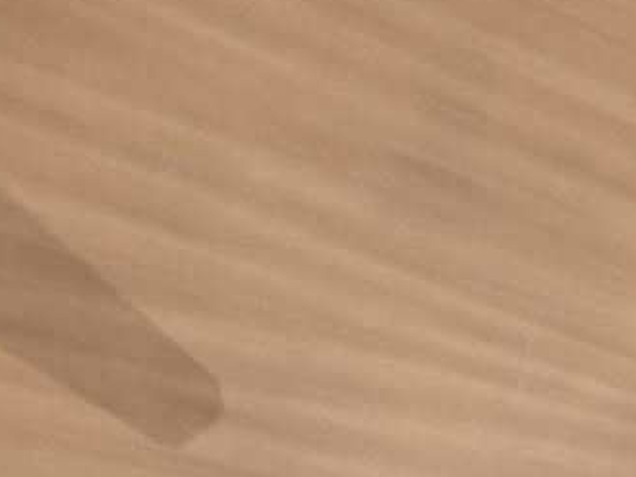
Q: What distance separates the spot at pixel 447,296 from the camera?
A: Seen from the camera, the spot at pixel 447,296 lies at a depth of 156 mm.
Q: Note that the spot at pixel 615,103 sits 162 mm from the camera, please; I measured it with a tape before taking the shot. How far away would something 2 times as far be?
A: That comes to 324 mm.
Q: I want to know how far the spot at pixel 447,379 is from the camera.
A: The depth of the spot at pixel 447,379 is 158 mm.
